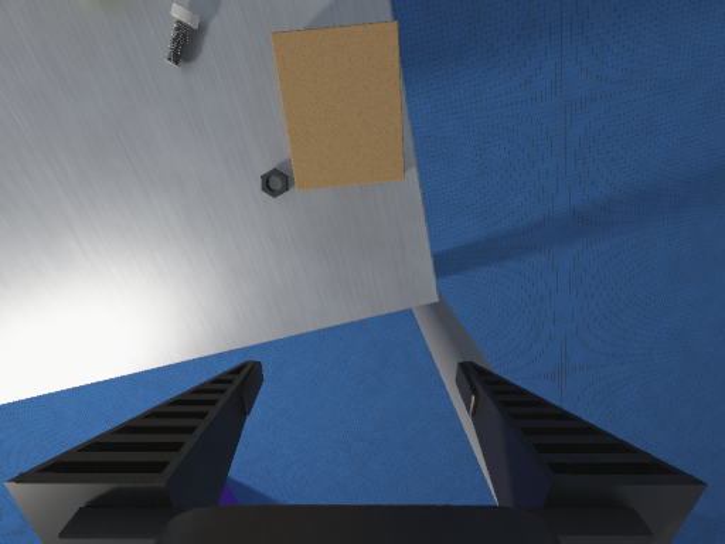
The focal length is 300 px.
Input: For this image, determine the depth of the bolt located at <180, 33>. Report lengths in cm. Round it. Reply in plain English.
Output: I'd say 20 cm.
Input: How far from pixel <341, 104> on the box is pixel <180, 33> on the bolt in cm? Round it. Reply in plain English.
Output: Around 12 cm.
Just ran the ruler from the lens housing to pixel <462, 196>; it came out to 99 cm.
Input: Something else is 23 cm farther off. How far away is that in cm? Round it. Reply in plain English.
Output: That would be 122 cm.
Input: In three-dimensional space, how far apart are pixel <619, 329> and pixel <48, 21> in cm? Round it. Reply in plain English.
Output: It comes to 163 cm.
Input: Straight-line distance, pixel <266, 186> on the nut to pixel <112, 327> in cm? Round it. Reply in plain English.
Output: It comes to 21 cm.
